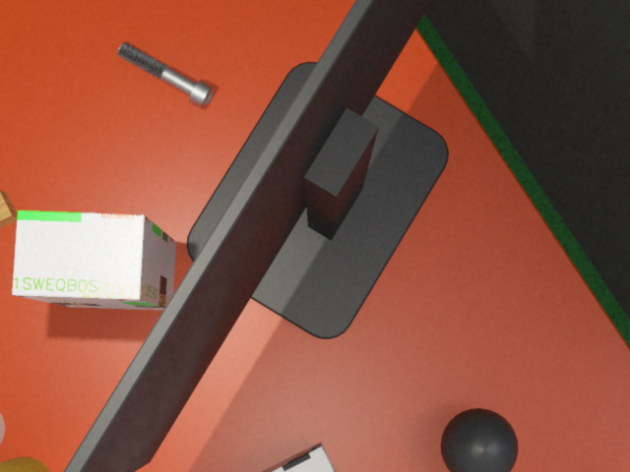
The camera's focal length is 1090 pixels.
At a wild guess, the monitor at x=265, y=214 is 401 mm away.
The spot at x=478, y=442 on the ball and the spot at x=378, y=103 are 319 mm apart.
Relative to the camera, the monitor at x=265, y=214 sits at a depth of 650 mm.
